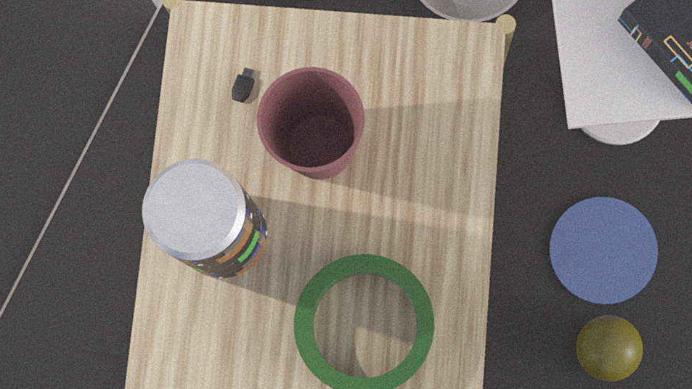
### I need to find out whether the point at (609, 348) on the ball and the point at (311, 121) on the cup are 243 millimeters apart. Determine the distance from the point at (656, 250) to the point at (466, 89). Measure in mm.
269

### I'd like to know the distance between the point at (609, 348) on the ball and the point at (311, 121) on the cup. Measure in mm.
319

